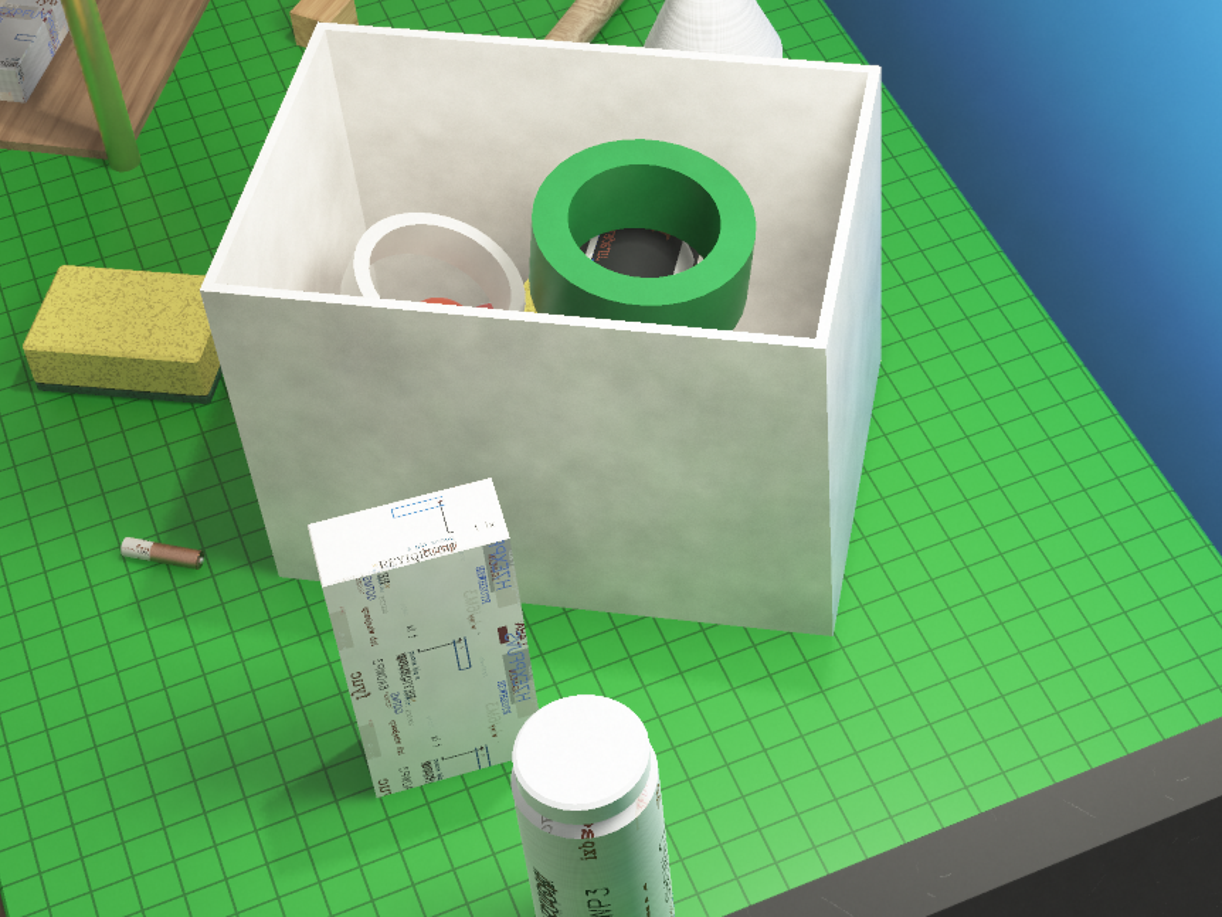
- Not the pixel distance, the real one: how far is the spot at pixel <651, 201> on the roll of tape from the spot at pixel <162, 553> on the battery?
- 0.33 metres
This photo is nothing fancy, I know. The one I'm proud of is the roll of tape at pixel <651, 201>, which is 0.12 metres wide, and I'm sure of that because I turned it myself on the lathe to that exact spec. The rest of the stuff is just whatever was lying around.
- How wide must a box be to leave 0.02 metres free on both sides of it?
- 0.16 metres
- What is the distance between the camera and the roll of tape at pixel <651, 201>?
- 1.41 metres
